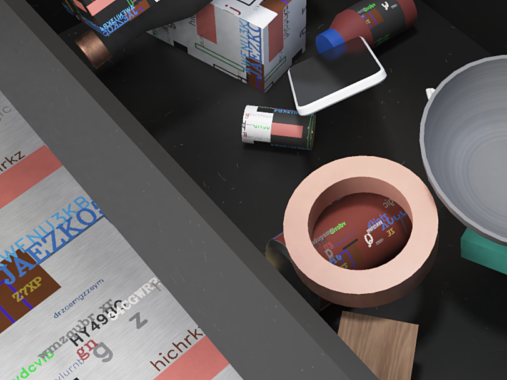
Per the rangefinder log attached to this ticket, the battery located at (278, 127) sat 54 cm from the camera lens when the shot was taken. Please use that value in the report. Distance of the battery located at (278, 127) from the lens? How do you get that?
Distance ≈ 54.0 cm (given)
There's nothing to calculate: the depth is 54.0 cm.
